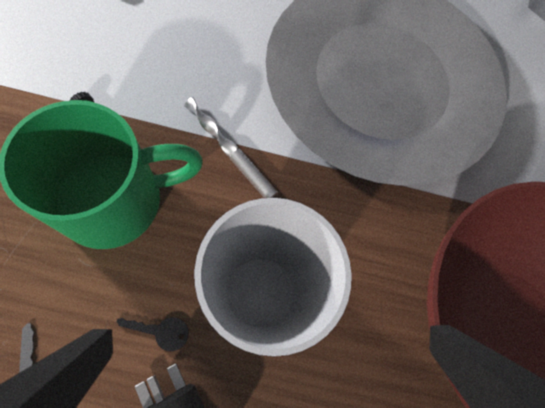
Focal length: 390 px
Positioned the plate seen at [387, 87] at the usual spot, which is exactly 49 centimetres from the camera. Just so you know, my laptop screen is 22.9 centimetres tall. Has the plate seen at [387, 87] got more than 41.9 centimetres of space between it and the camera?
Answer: Yes
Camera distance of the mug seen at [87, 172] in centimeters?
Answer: 41.7 centimetres
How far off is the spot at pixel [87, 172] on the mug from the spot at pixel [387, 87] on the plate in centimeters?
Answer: 36.4 centimetres
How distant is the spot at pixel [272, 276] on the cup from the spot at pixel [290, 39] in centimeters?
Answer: 29 centimetres
